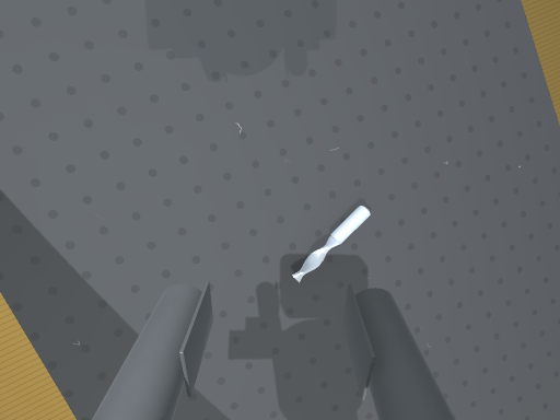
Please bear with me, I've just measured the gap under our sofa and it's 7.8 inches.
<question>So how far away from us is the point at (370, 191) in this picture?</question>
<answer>10.5 inches</answer>
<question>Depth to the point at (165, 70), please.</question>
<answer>9 inches</answer>
